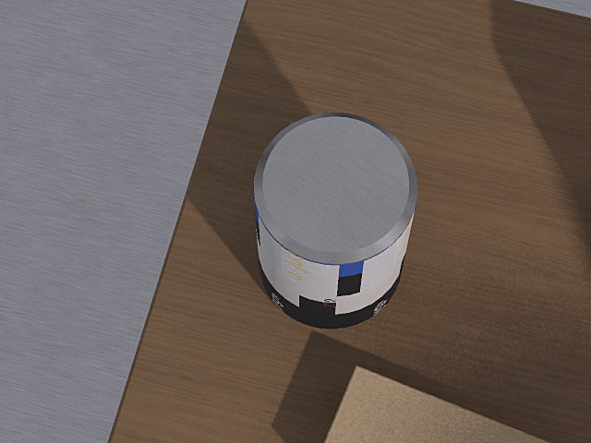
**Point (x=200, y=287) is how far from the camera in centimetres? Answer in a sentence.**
In camera coordinates, point (x=200, y=287) has a depth of 76 centimeters.

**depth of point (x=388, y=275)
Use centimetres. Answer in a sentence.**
The depth of point (x=388, y=275) is 70 centimeters.

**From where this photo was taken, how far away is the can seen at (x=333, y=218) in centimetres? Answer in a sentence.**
The camera depth at the can seen at (x=333, y=218) is 65 centimeters.

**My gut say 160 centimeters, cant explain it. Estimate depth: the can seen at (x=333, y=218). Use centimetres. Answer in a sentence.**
Along the camera's viewing axis, the can seen at (x=333, y=218) is 65 centimeters out.

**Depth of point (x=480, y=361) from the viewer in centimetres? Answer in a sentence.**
Point (x=480, y=361) is at a depth of 74 centimeters.

